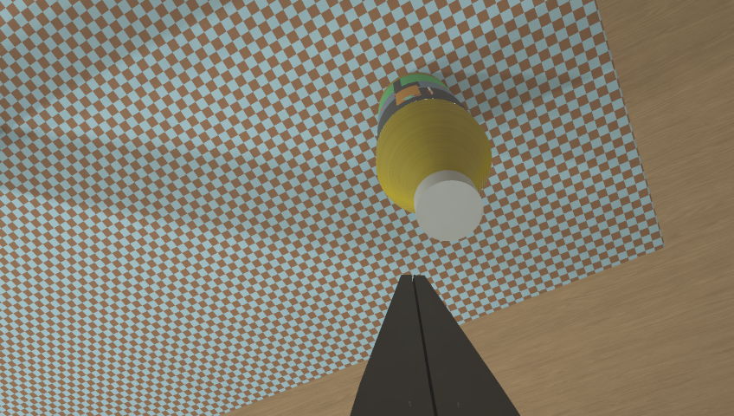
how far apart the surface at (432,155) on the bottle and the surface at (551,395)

approximately 1.618 meters

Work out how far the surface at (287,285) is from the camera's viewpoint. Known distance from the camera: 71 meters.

That 71 meters doesn't fit this picture. I'd estimate 0.472 meters.

